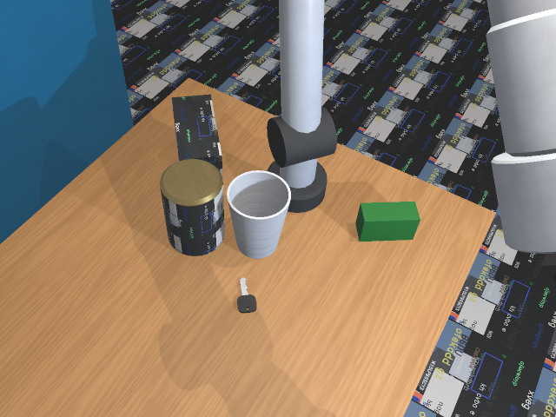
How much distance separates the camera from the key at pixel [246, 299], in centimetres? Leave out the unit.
71.6

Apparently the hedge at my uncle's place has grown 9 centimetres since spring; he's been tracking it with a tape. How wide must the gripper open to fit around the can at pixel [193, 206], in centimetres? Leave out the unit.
7.1

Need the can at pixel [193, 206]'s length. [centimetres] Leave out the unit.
12.4

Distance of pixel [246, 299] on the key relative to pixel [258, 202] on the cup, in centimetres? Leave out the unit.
12.6

